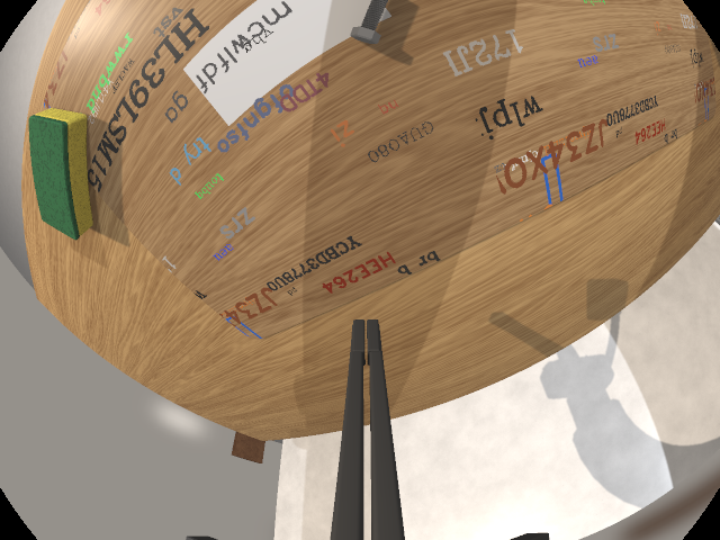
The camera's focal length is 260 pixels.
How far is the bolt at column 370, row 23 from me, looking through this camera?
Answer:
3.3 in
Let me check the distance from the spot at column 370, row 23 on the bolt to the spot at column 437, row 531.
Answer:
23.6 in
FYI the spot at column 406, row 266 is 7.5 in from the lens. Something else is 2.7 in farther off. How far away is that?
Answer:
10.2 in
